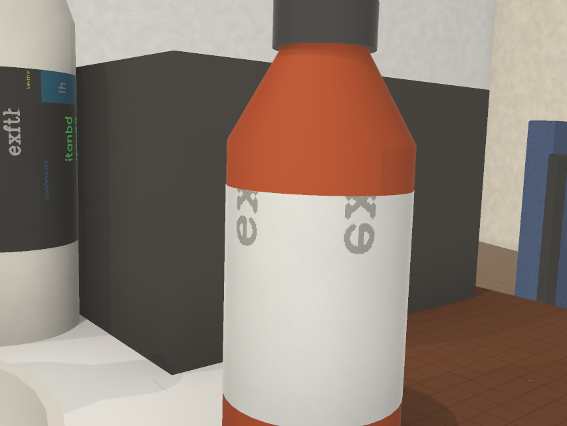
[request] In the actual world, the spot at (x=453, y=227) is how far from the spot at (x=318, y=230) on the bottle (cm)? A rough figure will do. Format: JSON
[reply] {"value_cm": 20}
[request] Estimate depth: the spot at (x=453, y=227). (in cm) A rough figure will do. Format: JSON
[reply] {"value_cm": 33}
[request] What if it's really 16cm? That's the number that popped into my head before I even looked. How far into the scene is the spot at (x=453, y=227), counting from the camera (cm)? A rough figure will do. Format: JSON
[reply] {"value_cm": 33}
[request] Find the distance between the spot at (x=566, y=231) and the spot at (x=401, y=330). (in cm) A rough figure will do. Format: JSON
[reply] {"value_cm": 226}
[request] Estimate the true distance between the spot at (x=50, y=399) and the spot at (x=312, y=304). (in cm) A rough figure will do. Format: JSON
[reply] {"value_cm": 6}
